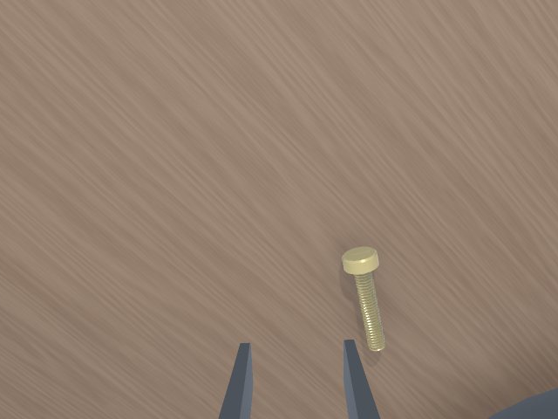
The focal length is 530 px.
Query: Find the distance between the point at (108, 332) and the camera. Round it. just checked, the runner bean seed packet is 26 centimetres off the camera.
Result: Measured from the camera, the point at (108, 332) is 24 centimetres away.
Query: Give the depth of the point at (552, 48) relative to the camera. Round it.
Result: Relative to the camera, the point at (552, 48) sits at a depth of 20 centimetres.
